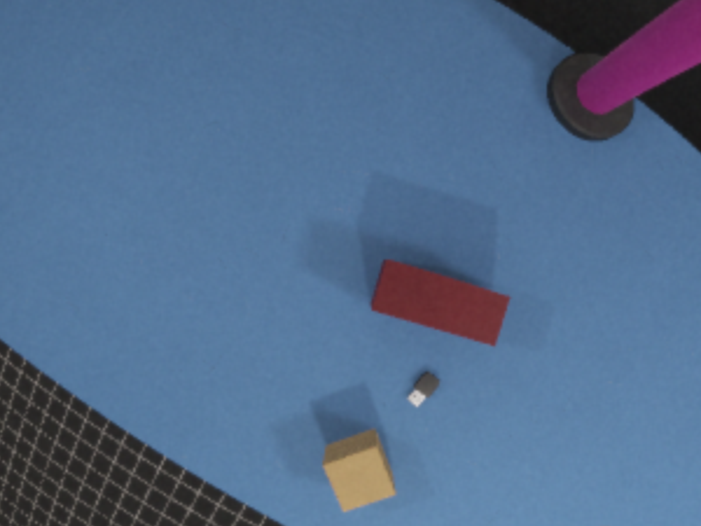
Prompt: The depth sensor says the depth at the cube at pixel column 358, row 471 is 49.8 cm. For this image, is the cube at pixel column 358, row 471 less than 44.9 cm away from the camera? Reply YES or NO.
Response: NO

